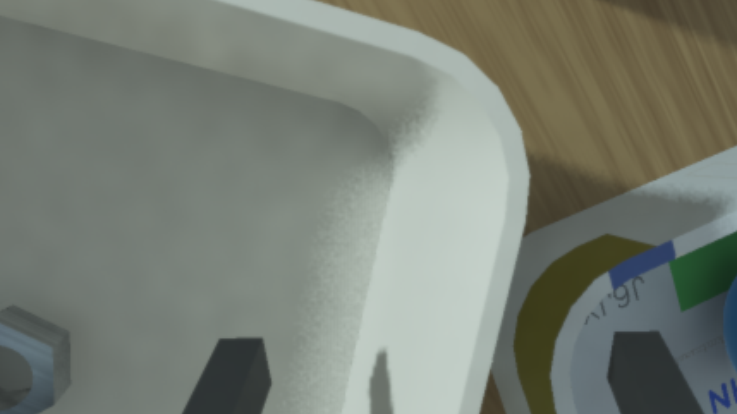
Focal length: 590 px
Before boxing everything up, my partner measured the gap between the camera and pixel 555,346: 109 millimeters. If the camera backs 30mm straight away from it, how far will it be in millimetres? That comes to 139mm.
